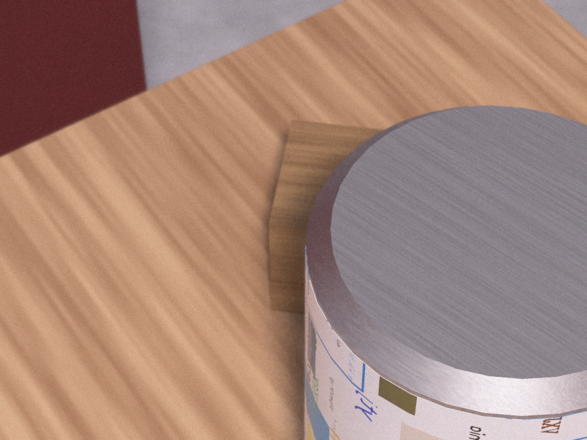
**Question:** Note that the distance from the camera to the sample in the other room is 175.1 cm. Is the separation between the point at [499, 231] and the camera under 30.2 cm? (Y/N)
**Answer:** Y

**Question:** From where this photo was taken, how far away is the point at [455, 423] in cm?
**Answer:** 22

